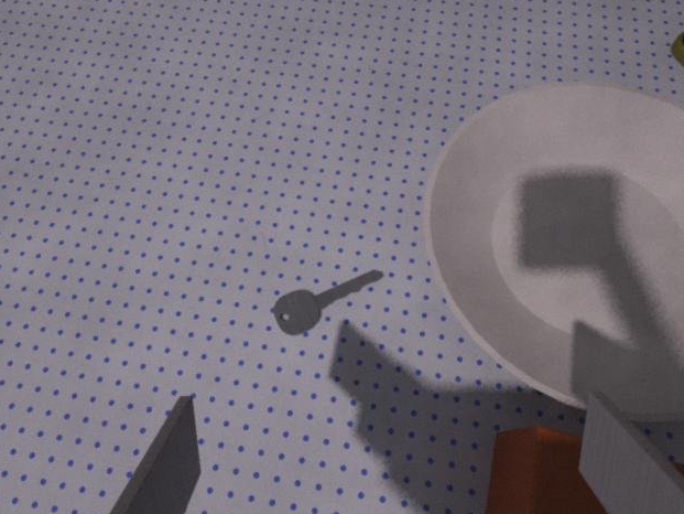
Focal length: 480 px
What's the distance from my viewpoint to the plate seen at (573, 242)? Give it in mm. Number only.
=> 227
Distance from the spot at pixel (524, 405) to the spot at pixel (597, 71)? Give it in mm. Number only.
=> 193
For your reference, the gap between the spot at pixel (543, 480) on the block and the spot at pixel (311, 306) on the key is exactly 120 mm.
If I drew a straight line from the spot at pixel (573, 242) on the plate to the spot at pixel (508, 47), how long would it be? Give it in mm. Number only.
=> 132
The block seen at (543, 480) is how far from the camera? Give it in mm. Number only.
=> 152
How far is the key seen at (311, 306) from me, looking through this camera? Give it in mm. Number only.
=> 229
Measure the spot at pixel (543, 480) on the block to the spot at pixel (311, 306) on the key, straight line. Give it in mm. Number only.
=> 120
